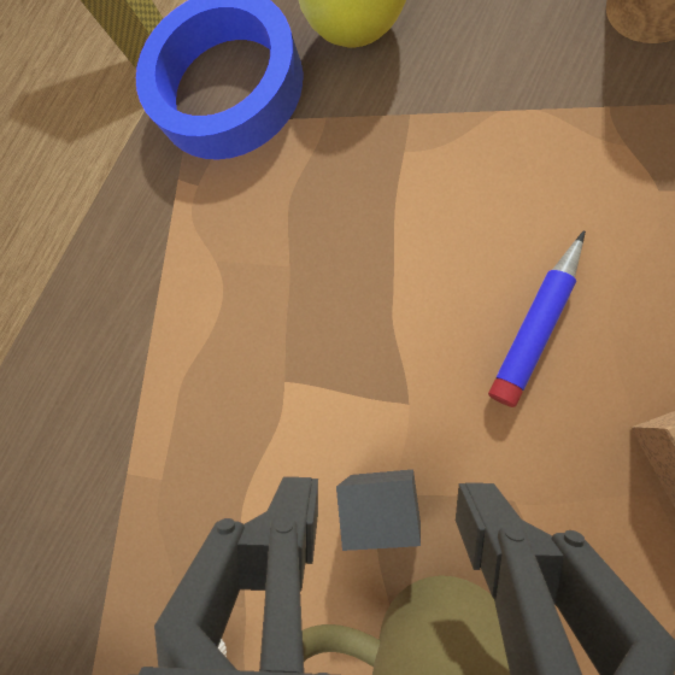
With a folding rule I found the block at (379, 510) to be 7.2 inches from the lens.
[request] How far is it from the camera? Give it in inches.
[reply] 7.2 inches
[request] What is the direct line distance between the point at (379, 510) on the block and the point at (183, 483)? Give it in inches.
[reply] 4.8 inches
